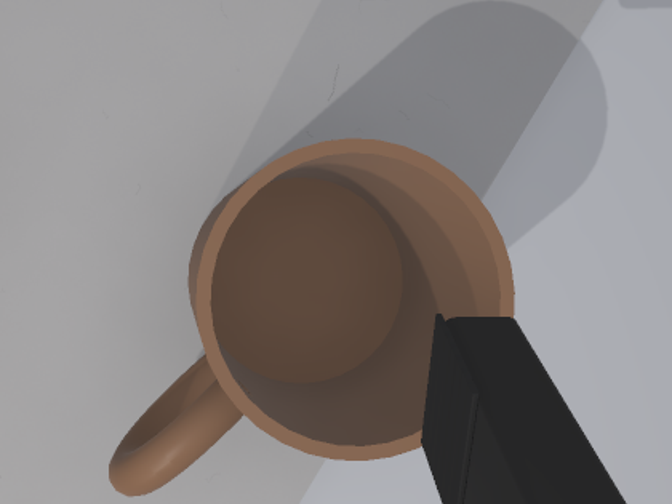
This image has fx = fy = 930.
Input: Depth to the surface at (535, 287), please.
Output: 29.2 cm
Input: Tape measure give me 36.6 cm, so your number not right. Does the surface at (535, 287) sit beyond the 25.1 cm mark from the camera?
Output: yes
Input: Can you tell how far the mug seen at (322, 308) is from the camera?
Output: 34.4 cm
